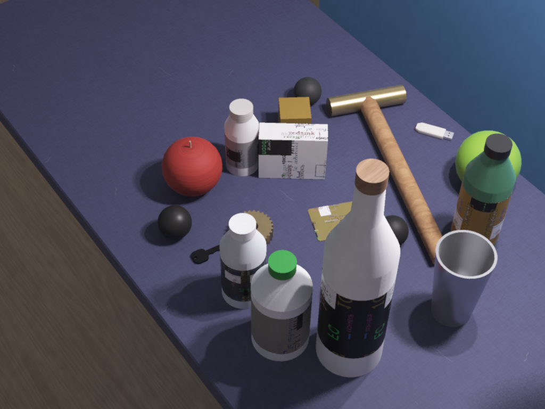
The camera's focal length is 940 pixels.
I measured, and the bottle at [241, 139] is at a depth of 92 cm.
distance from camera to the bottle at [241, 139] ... 92 cm
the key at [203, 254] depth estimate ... 89.2 cm
